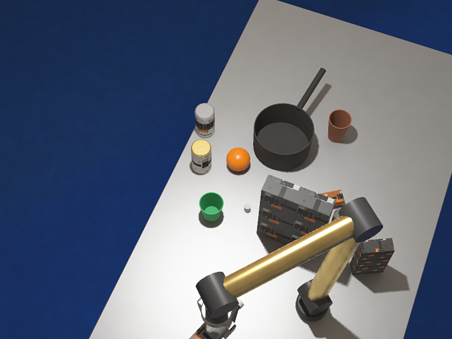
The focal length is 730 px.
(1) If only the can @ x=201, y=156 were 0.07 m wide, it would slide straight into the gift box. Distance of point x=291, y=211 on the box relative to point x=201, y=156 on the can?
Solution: 0.39 m.
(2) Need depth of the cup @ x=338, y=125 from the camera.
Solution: 2.52 m.
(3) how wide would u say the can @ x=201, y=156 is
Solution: 0.06 m.
